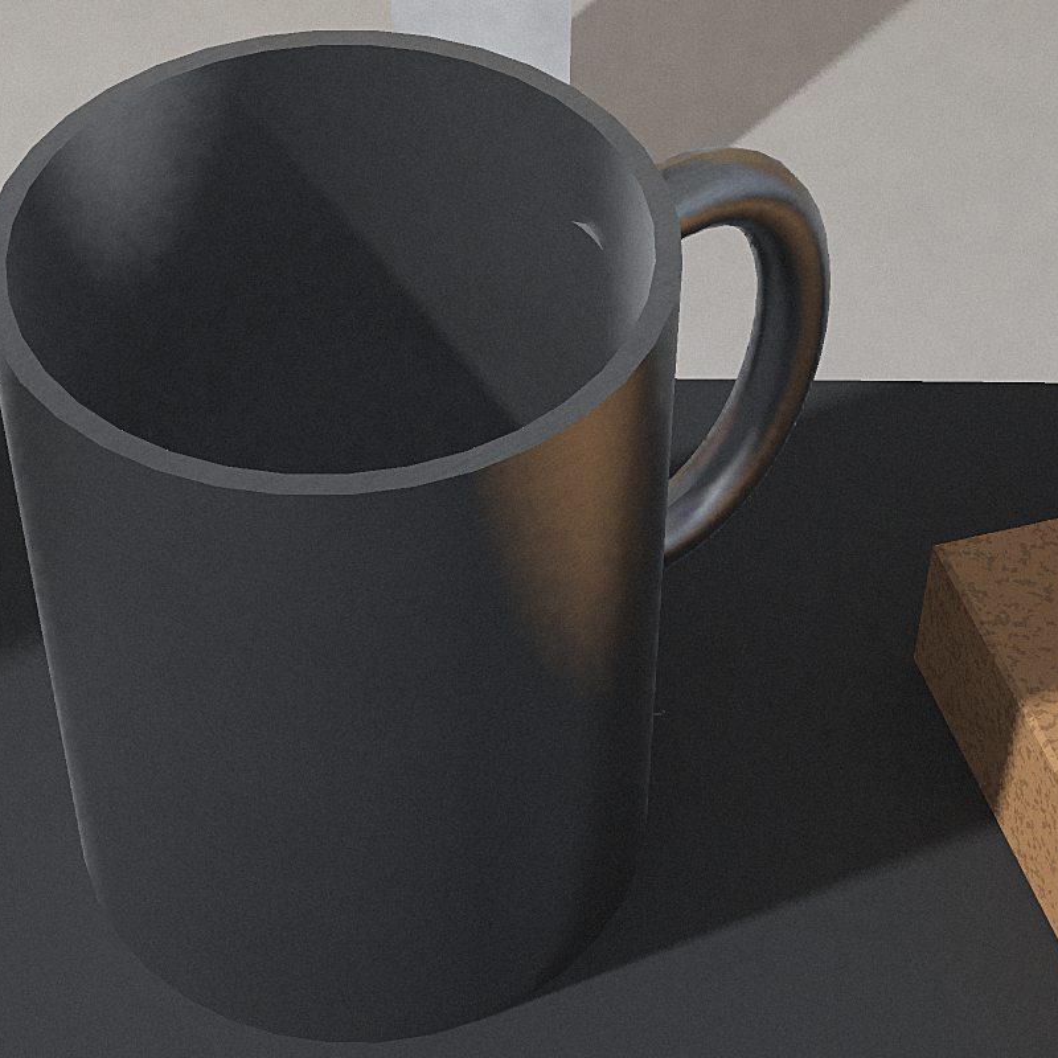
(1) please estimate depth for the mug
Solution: 30 centimetres
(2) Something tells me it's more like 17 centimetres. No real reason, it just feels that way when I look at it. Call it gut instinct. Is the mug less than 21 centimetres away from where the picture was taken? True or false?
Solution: False
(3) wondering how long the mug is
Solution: 12.8 centimetres
